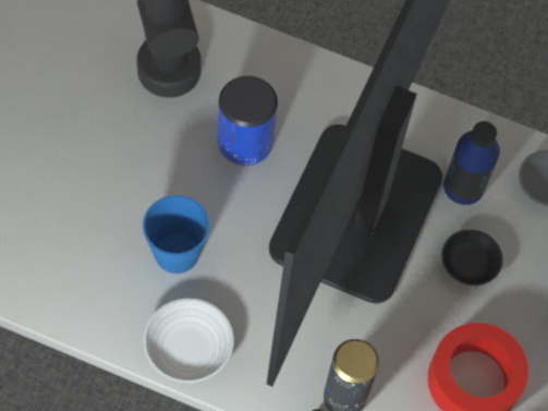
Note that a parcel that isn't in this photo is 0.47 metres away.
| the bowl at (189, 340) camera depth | 1.7 metres. |
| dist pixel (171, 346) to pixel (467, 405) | 0.4 metres. |
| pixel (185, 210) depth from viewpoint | 1.7 metres. |
